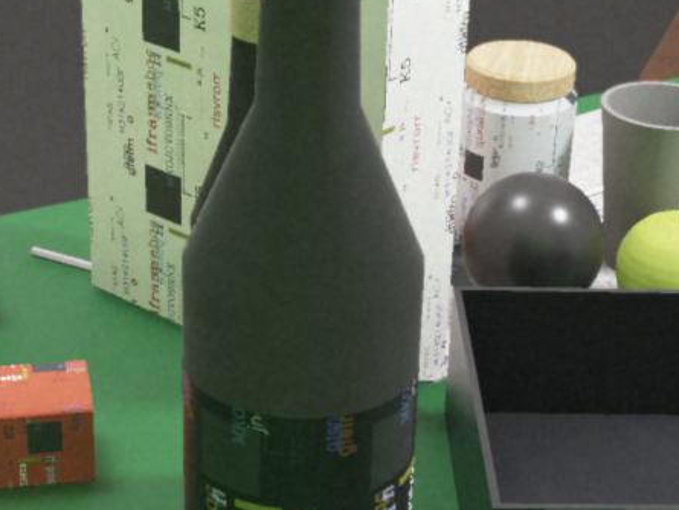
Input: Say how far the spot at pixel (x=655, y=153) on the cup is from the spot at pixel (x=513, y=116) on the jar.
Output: roughly 7.5 centimeters
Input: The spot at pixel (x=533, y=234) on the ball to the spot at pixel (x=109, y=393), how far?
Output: roughly 21.8 centimeters
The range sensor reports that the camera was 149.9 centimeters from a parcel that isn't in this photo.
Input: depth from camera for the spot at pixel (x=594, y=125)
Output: roughly 115.2 centimeters
